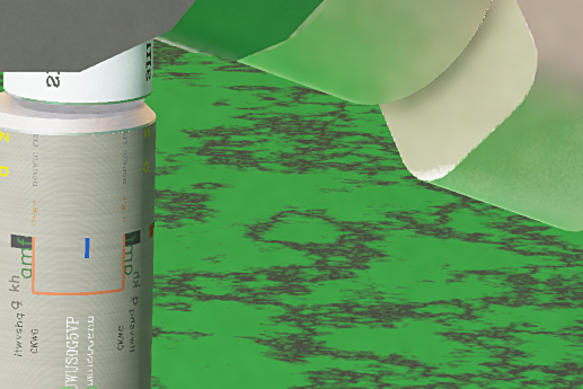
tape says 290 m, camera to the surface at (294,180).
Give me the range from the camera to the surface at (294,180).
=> Roughly 290.2 centimetres. The 290 m figure must have the wrong number or unit.
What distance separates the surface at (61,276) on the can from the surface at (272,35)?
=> roughly 63.3 centimetres
